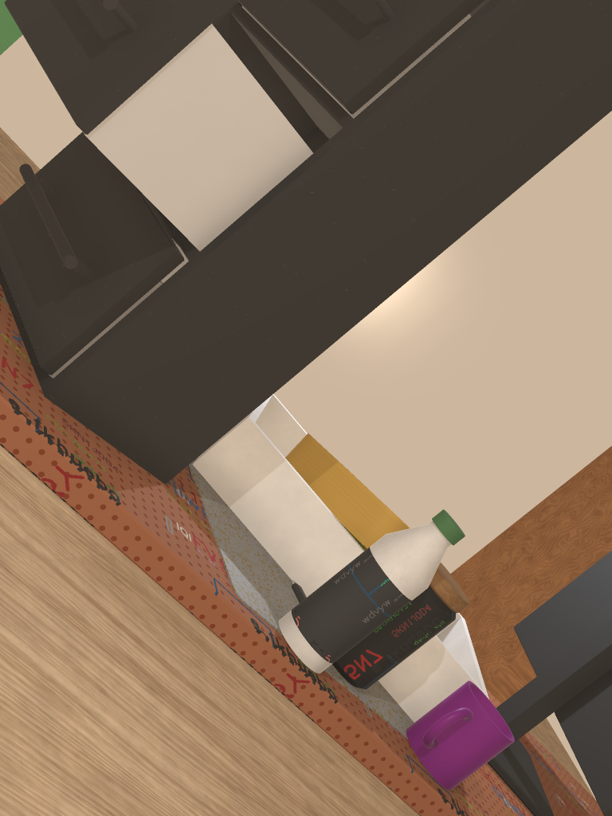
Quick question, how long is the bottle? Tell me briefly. close to 17.9 centimetres
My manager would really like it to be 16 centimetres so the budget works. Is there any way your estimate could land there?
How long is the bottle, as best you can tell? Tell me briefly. Somewhere around 17.9 centimetres.
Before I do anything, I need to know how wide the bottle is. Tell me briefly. I'd estimate 5.7 centimetres.
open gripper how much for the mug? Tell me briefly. Around 7 centimetres, I'd say.
